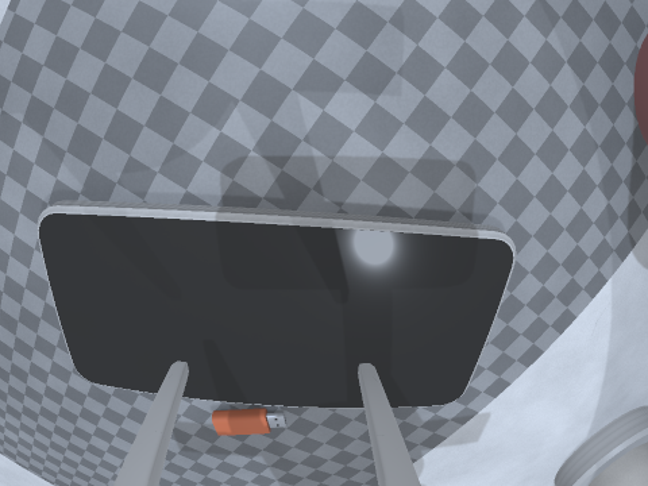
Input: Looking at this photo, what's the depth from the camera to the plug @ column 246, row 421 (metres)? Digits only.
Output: 0.141
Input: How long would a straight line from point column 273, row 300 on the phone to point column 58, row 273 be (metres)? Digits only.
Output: 0.072
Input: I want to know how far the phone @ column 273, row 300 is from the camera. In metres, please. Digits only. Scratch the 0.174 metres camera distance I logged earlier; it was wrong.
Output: 0.115
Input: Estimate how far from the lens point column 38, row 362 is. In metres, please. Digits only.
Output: 0.134
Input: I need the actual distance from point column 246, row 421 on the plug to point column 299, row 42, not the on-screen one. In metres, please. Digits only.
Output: 0.134
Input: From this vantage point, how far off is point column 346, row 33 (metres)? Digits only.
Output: 0.093
